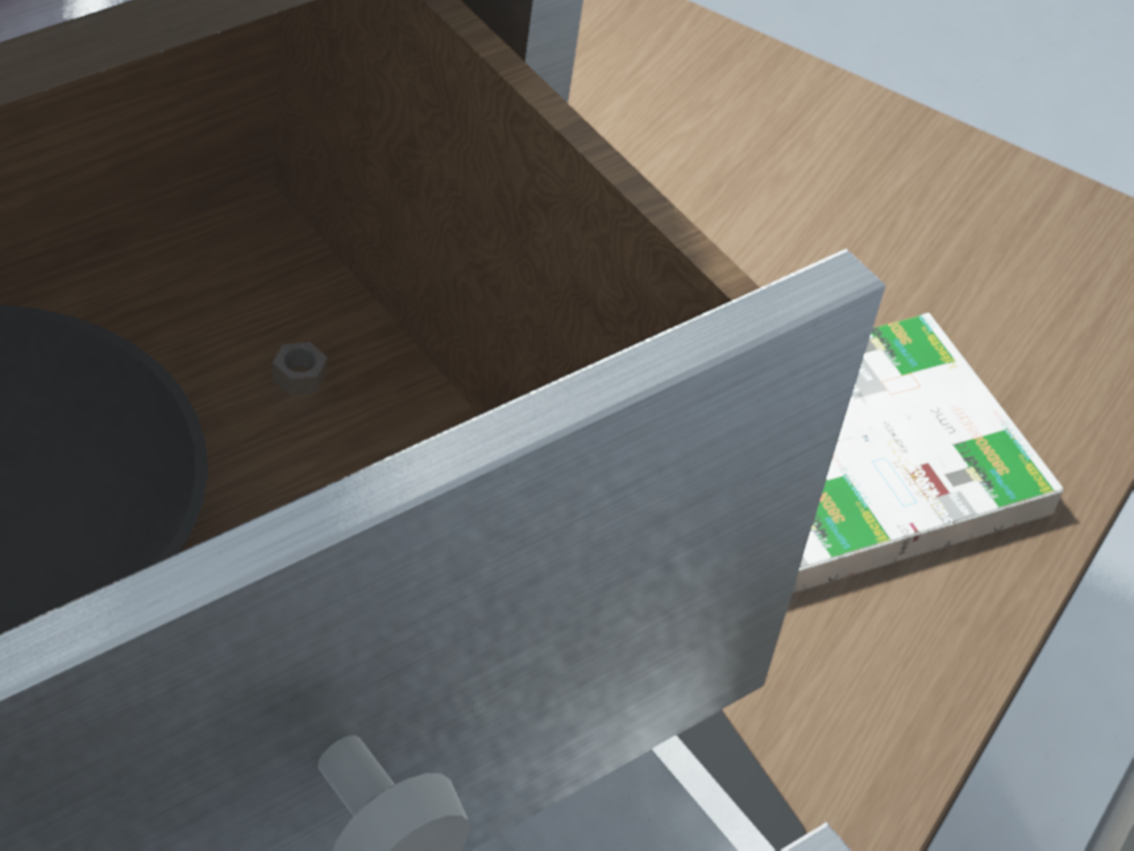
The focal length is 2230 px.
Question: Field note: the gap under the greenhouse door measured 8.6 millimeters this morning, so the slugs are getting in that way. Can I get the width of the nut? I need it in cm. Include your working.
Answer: Depth ≈ 59.4 cm
Edges: (273, 368), (325, 368)
Size in pixels = 325 - 273 = 52 px
Actual size = depth * size in pixels / focal length = 59.4 * 52 / 2230 = 1.4 cm
